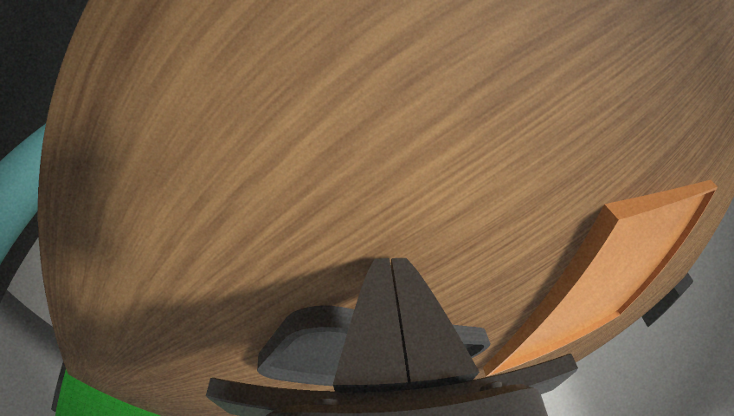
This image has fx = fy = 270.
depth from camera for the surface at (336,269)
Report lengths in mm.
around 93 millimeters

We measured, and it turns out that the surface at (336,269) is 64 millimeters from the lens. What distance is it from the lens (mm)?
64 millimeters

